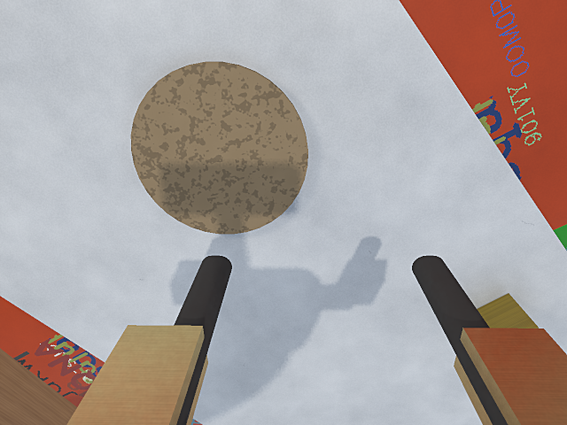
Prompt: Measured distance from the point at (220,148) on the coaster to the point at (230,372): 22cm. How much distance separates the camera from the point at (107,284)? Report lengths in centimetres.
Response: 29cm

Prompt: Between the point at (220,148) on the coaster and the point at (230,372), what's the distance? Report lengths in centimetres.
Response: 22cm

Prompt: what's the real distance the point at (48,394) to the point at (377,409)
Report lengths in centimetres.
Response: 196cm

